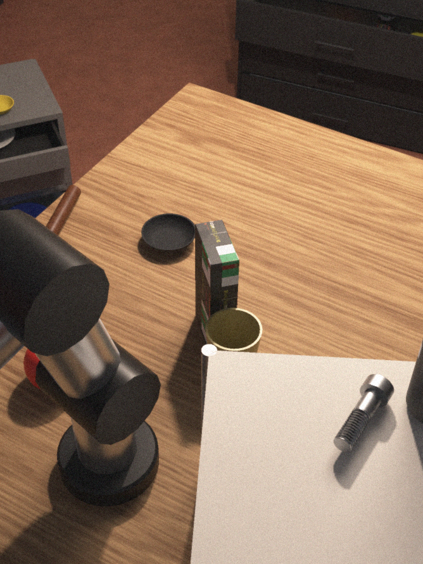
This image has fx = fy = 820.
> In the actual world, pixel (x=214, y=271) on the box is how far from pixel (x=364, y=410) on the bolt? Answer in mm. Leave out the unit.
350
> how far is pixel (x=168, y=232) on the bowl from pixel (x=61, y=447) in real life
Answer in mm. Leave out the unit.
467
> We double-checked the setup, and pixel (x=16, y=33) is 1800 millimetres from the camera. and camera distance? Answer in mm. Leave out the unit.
1800
